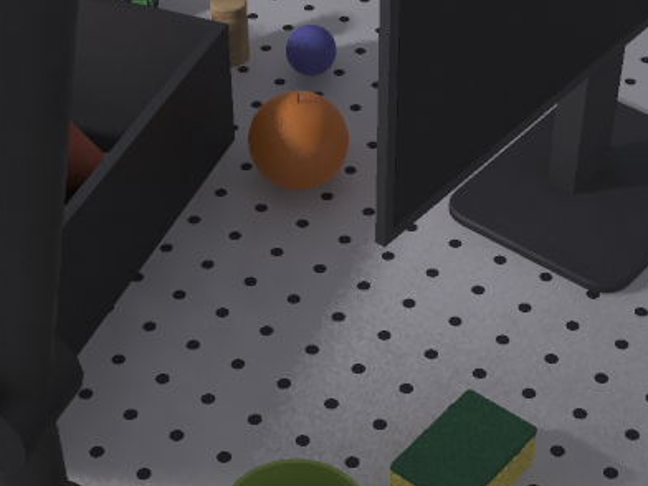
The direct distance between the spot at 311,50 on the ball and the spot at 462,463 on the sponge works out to 495 mm.
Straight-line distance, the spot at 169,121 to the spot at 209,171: 111 mm.
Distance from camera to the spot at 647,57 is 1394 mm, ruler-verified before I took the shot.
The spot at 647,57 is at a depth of 1394 mm.
